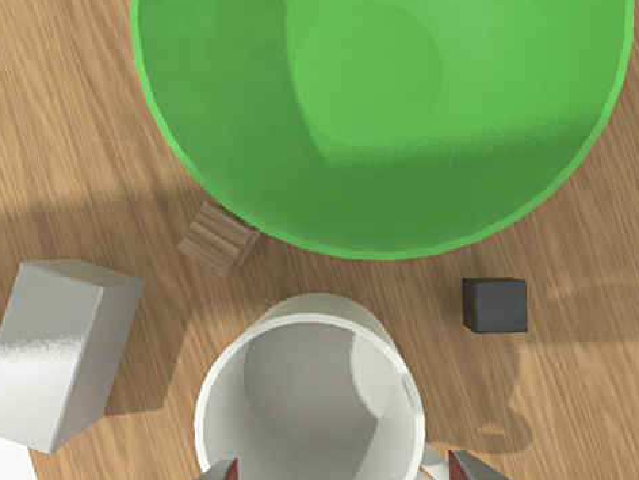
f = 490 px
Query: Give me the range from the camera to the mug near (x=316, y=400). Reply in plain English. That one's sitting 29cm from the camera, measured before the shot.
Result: 29cm from the camera.
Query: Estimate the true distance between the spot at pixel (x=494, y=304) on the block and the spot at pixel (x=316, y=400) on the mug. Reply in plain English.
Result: 11.8cm
